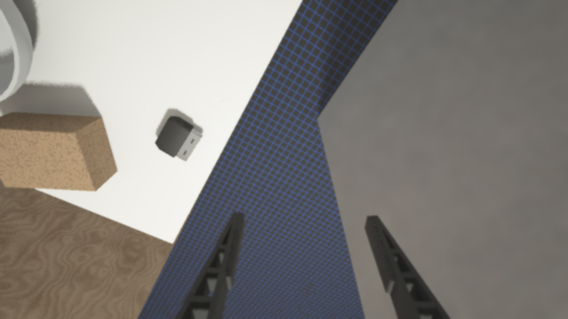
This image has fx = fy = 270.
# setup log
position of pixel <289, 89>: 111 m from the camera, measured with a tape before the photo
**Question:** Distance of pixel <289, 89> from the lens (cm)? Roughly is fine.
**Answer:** I think there's been a mix-up: it looks like 111 centimetres, not 111 m.

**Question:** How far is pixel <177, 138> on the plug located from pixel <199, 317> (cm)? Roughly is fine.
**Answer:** I'd say 18 centimetres.

